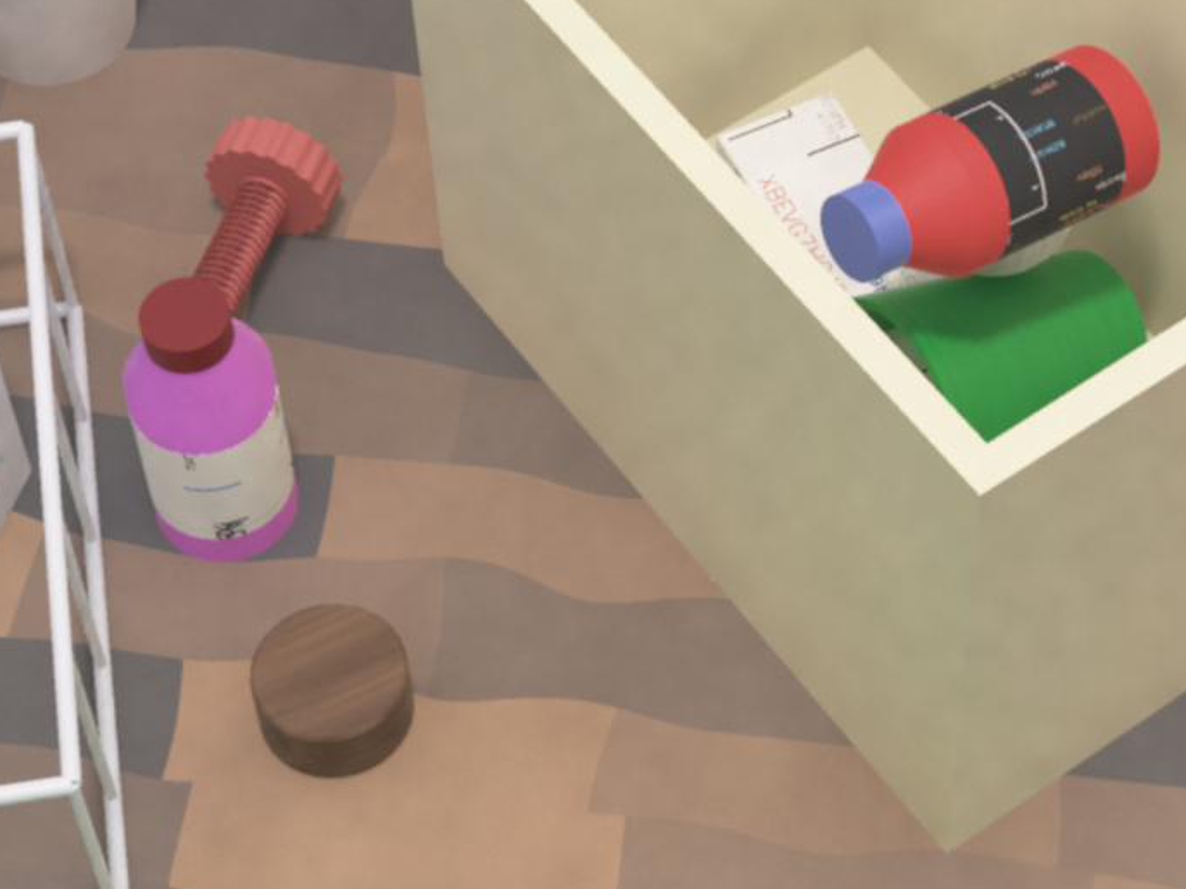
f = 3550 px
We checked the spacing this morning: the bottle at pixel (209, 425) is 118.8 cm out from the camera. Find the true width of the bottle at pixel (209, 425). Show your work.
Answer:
Depth ~ 118.8 cm (given)
Endpoints: (137, 436), (278, 401)
Span in pixels = sqrt((278 - 137)**2 + (436 - 401)**2) = 145 px
Real span = depth * span in pixels / focal length = 118.8 * 145 / 3550 = 4.9 cm
